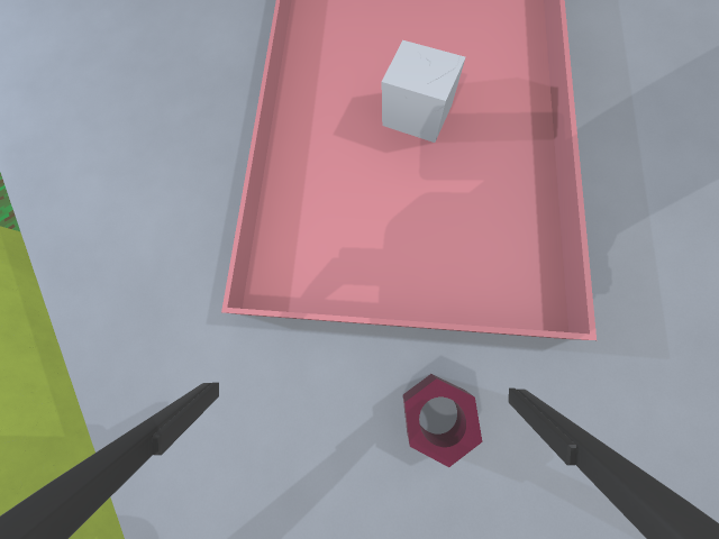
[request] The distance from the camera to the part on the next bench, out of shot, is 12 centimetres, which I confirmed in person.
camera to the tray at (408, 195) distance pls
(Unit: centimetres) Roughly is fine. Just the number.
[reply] 17
